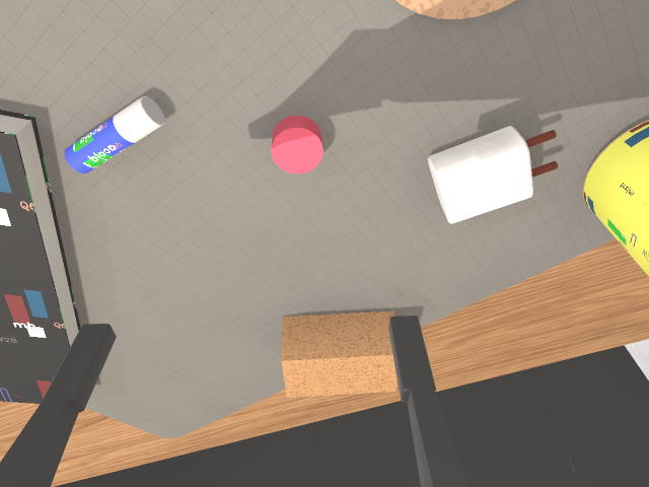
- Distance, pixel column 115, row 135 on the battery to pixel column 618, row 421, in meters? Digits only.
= 0.61
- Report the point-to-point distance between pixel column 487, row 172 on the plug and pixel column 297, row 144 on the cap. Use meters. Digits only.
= 0.092
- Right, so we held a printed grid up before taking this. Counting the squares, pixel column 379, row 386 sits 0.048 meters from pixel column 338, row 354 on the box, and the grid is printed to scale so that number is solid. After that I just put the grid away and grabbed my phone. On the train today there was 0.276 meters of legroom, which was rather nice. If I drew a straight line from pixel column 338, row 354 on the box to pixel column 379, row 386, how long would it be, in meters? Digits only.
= 0.048
